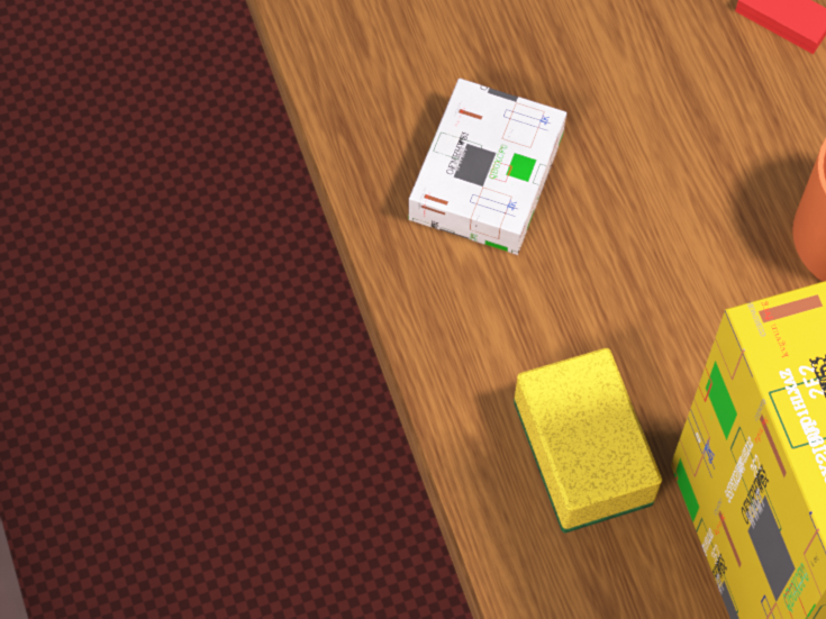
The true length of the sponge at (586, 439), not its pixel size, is 3.6 inches.
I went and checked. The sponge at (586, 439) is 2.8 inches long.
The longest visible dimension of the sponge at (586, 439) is 2.8 inches.
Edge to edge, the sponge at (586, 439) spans 1.9 inches.
